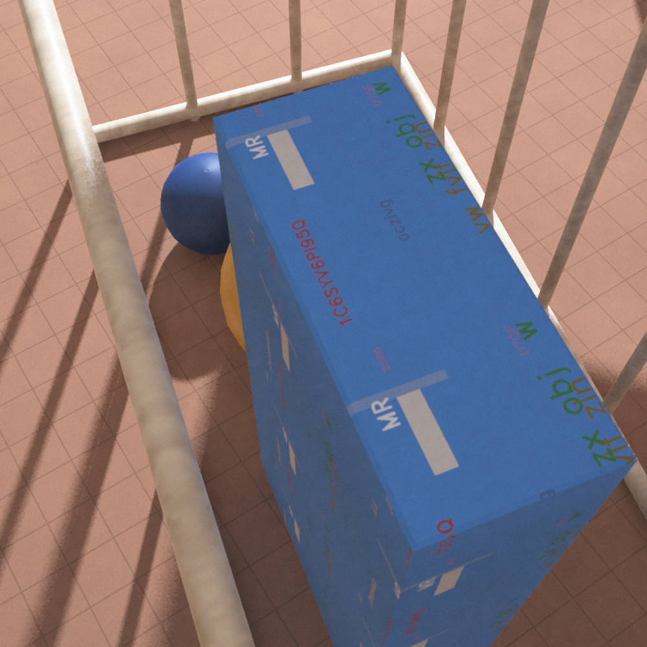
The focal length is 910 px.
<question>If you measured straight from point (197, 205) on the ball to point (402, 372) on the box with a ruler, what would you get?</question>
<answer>approx 20.8 cm</answer>
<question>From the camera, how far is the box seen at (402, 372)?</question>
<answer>It's 14.3 cm away.</answer>
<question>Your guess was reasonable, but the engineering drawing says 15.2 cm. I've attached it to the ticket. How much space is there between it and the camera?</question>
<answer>The camera is 15.2 cm from the box seen at (402, 372).</answer>
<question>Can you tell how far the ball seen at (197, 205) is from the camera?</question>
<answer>That's 35.7 cm.</answer>
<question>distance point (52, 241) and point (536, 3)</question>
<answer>22.2 cm</answer>
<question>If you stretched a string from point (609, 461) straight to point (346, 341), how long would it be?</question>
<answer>4.7 cm</answer>
